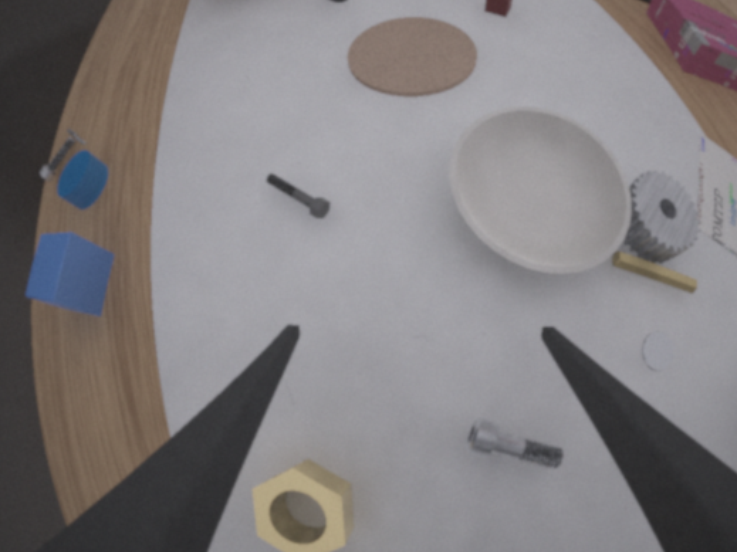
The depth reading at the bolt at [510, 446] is 12.5cm.
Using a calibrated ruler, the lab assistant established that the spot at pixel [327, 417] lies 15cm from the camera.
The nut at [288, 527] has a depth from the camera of 12.8cm.
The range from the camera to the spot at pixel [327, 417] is 15cm.
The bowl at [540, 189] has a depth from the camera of 16.1cm.
